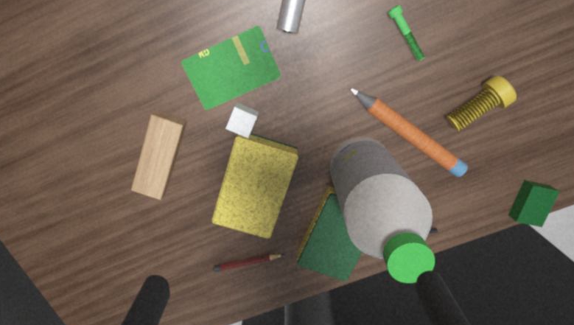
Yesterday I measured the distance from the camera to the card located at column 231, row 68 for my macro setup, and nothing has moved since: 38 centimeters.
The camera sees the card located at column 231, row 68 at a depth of 38 centimeters.
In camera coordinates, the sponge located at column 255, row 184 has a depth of 39 centimeters.
